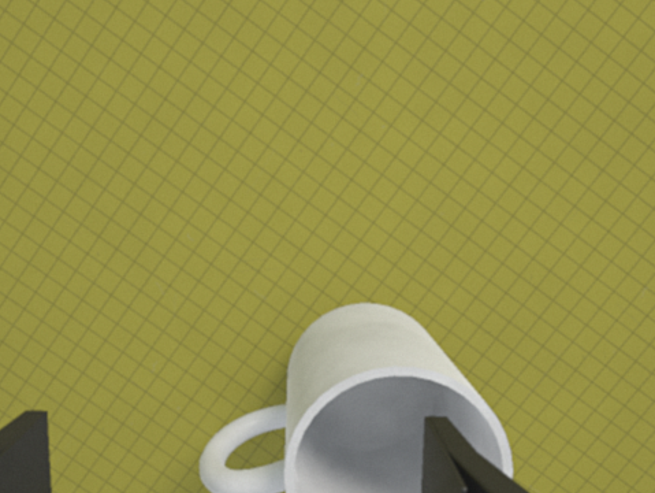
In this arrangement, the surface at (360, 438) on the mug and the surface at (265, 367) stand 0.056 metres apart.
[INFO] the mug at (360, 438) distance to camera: 0.272 metres
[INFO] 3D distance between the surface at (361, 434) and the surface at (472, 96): 0.163 metres
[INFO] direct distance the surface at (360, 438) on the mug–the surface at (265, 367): 0.056 metres
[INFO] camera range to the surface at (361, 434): 0.272 metres
